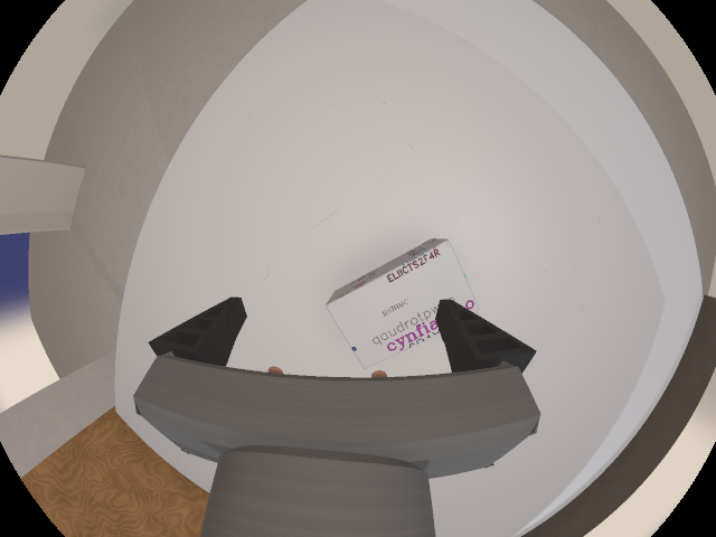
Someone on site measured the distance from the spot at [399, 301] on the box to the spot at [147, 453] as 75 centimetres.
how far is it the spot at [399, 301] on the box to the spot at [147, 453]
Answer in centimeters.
75 centimetres
